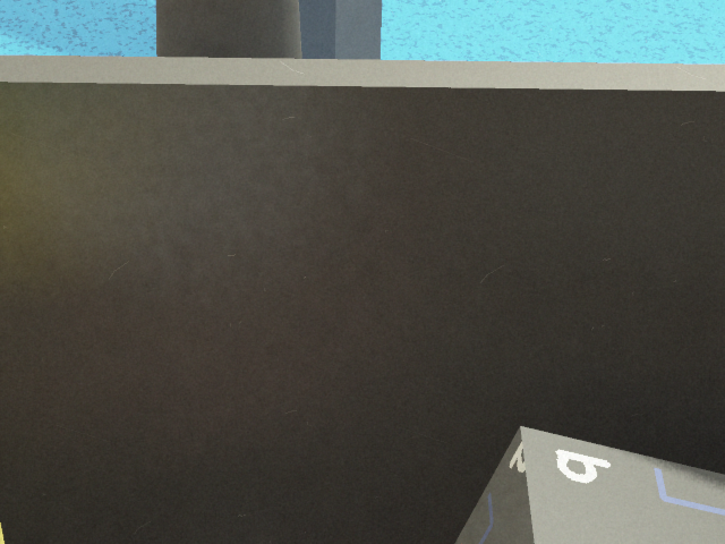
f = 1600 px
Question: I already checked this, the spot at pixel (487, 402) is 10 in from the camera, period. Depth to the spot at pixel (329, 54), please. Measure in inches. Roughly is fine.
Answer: 55 in

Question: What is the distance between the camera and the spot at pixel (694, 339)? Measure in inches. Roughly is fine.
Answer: 10 in

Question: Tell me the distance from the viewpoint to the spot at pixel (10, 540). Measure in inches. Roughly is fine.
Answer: 11 in

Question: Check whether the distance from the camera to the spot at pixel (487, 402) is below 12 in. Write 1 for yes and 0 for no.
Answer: 1

